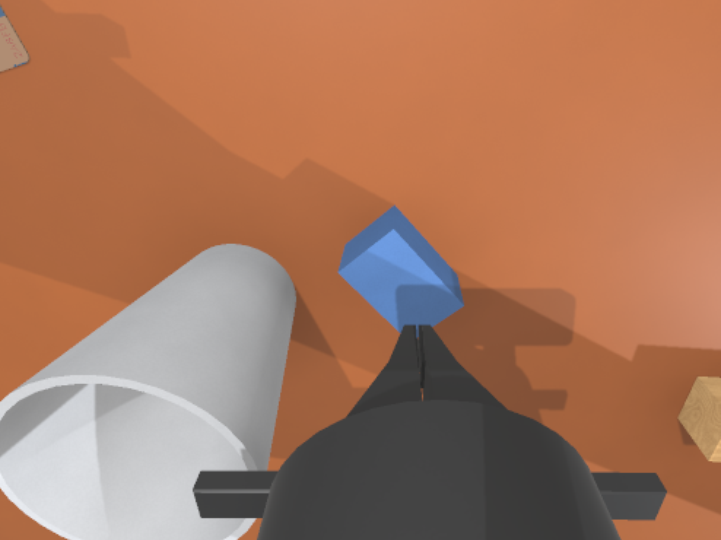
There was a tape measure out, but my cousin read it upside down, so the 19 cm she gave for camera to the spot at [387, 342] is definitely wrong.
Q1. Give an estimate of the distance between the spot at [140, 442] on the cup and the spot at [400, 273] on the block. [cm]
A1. 12.5

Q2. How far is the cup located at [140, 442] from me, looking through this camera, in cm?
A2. 19.1

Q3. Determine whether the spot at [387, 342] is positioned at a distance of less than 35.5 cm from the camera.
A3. yes

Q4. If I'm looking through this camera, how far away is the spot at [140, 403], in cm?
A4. 20

